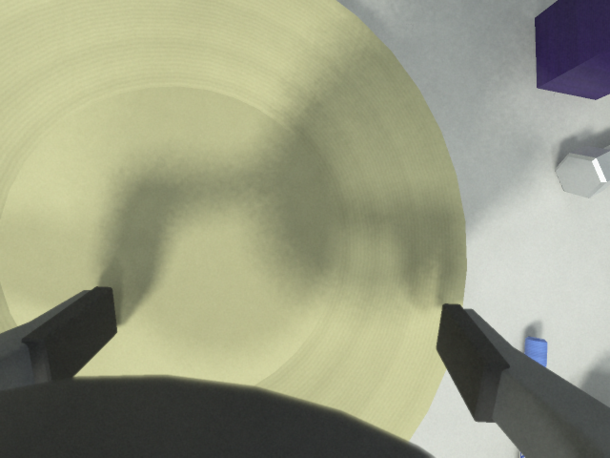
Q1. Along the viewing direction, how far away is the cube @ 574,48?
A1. approx. 150 mm

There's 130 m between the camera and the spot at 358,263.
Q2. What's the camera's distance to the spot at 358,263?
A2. That 130 m doesn't fit this picture. I'd estimate 129 mm.

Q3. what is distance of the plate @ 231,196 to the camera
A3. approx. 124 mm

